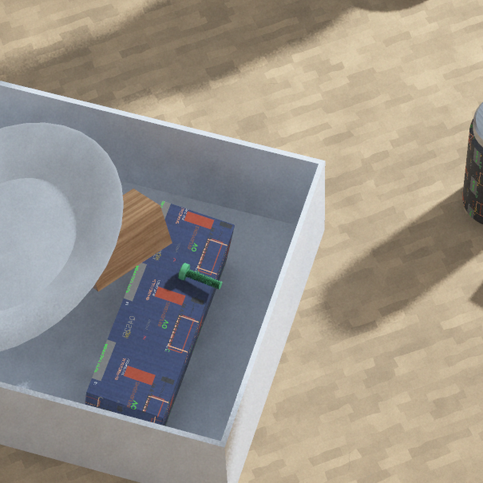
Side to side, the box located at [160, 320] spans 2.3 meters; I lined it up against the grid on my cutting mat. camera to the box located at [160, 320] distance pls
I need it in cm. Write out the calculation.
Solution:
2.3 meters can't be right, so I'll go by the picture.
Physical span: about 7.4 cm
Edge pixels: (123, 301), (200, 329)
Apparent span = sqrt((200 - 123)^2 + (329 - 301)^2) = 82 px
Focal length: about 2130 px
Depth = focal length * physical span / apparent span = 2130 * 7.4 / 82 = 192.2 cm
